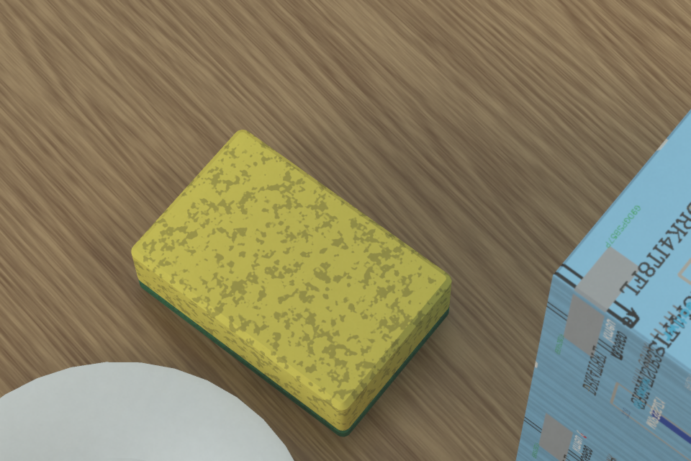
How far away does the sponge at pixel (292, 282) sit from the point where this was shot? 739 mm
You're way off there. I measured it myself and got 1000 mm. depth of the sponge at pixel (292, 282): 1000 mm
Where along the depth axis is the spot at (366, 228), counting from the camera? 1011 mm
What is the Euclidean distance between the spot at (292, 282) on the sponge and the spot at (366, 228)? 45 mm
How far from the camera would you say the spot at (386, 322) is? 991 mm
